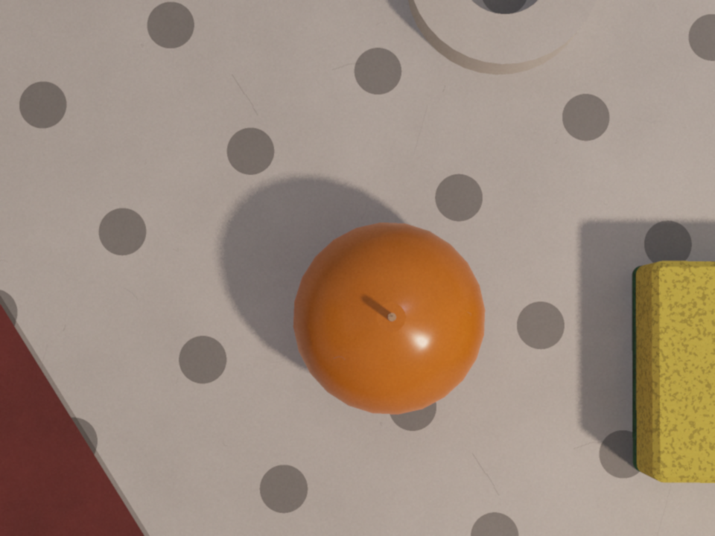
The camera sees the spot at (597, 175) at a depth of 0.466 m.
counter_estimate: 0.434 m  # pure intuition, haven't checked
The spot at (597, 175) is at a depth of 0.466 m.
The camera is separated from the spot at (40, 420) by 1.285 m.
